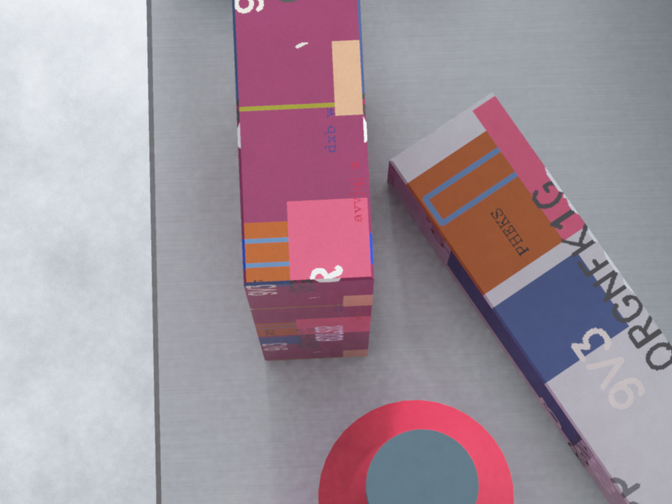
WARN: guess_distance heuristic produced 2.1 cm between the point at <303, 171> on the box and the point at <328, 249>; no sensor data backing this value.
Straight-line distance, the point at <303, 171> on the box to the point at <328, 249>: 2.3 cm.
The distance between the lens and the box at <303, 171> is 63 cm.
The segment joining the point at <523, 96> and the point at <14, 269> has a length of 80.4 cm.
